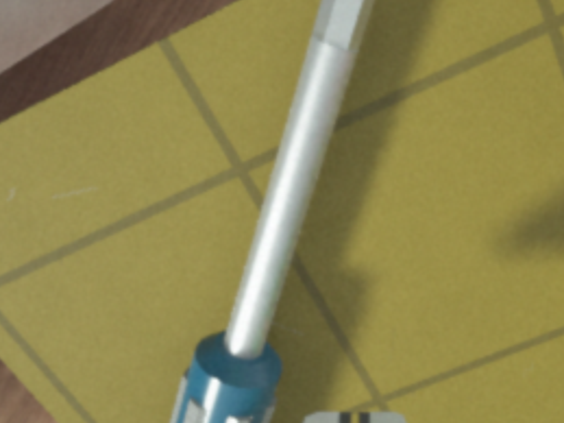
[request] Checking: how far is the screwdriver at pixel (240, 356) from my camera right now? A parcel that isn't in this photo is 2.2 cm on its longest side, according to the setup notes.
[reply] About 13.7 cm.
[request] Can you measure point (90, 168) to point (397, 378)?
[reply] About 7.1 cm.
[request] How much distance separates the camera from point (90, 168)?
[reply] About 13.8 cm.
